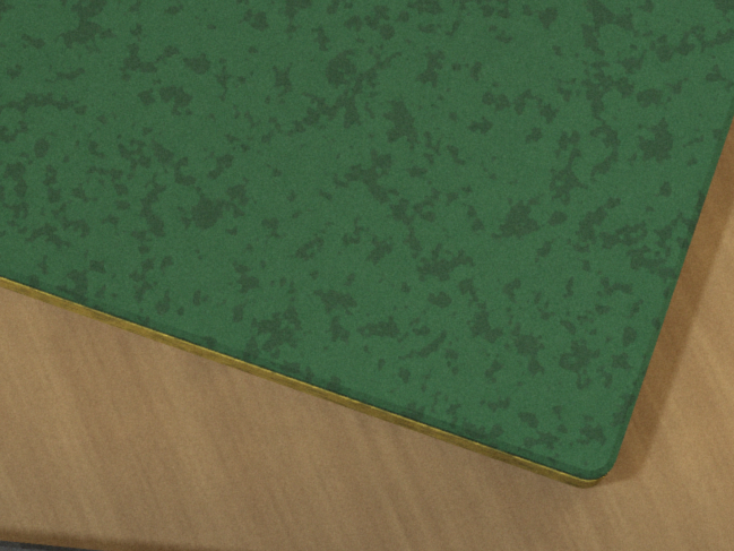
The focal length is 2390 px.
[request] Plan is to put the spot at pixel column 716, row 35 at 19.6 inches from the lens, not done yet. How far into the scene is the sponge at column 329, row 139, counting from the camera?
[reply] The sponge at column 329, row 139 sits about 13.1 inches away.
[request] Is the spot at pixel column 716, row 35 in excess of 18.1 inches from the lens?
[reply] nope
